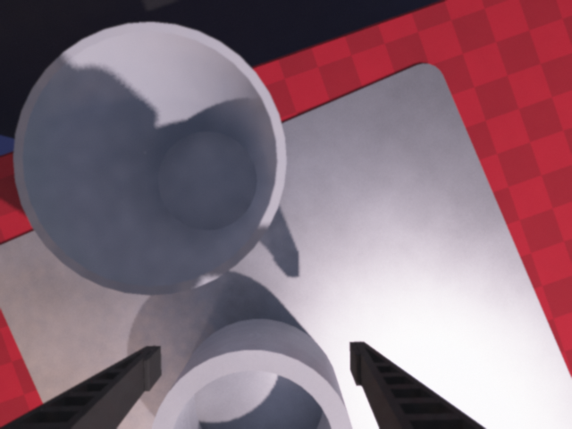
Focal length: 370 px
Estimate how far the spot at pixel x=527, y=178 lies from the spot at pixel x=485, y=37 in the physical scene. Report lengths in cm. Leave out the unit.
8.7
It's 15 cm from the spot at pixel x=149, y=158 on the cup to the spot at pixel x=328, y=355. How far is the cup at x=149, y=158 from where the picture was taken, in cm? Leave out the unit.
19.7
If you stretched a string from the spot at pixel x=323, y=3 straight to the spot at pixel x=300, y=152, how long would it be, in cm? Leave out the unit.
41.4
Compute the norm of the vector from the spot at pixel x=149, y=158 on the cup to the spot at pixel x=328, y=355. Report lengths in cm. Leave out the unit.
15
